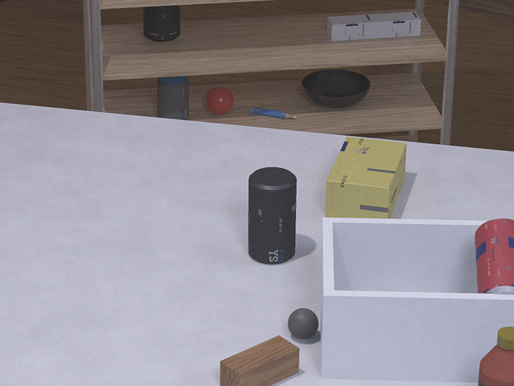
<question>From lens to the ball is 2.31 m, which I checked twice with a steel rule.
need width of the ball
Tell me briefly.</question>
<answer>0.04 m wide.</answer>
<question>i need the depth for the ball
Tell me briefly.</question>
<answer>Depth: 2.31 m.</answer>
